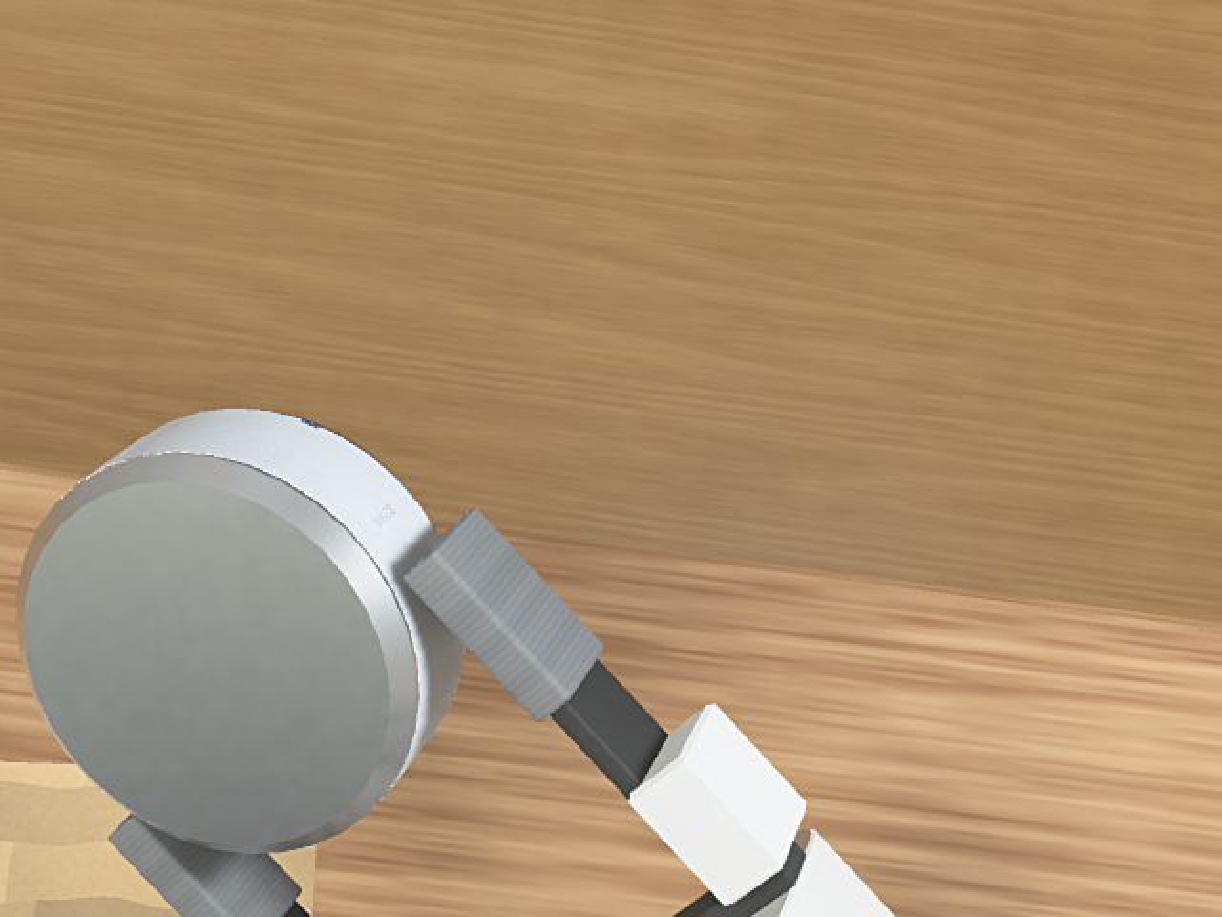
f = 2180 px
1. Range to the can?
16 in from the camera.
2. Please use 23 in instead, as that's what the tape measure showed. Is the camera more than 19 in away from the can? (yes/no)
Yes.
